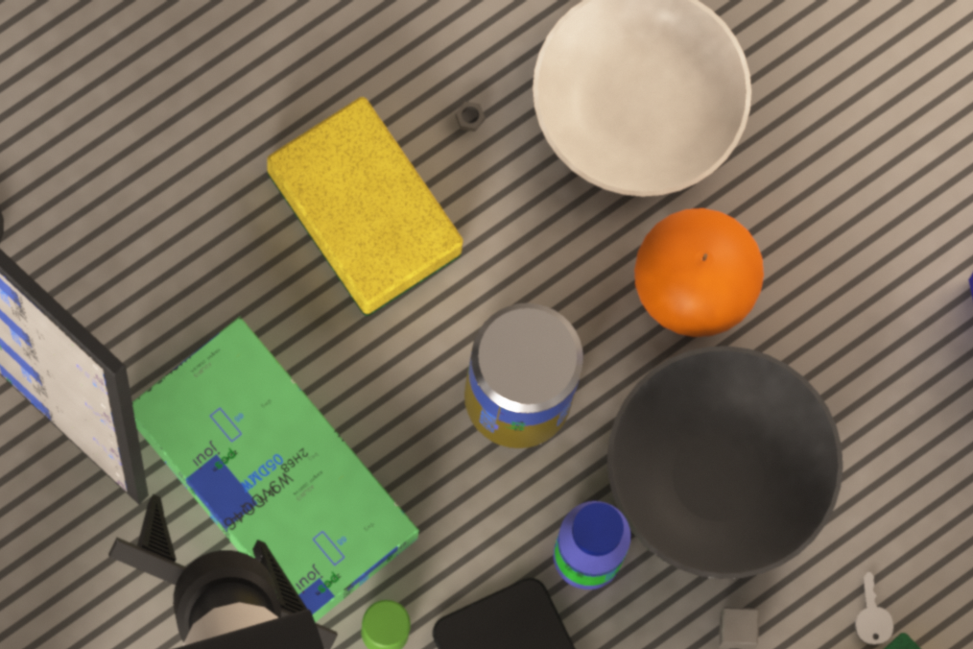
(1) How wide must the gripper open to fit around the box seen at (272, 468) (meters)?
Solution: 0.09 meters
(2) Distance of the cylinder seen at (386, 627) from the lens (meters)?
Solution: 2.77 meters
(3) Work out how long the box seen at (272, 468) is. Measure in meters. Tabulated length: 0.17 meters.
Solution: 0.17 meters
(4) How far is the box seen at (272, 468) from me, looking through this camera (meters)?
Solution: 2.72 meters
